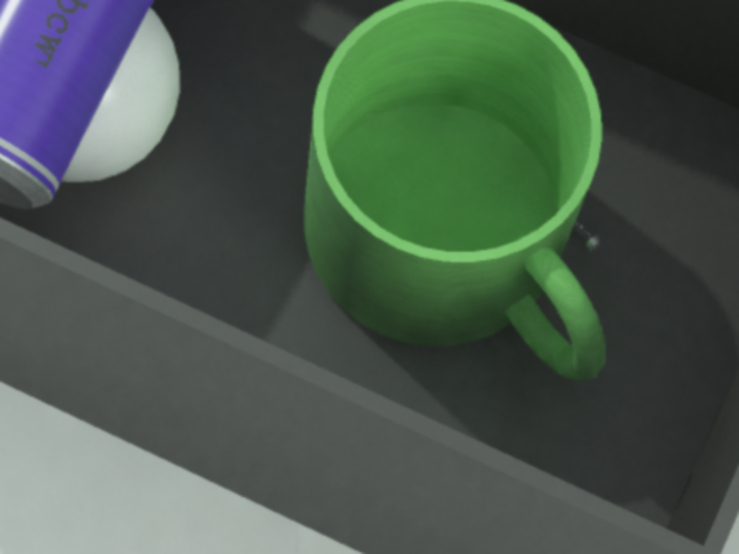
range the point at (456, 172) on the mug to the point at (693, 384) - 105 millimetres
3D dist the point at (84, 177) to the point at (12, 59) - 88 millimetres
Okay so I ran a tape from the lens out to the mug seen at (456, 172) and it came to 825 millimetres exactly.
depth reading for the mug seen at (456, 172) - 825 millimetres
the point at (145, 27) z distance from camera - 786 millimetres
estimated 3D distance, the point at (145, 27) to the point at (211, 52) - 57 millimetres
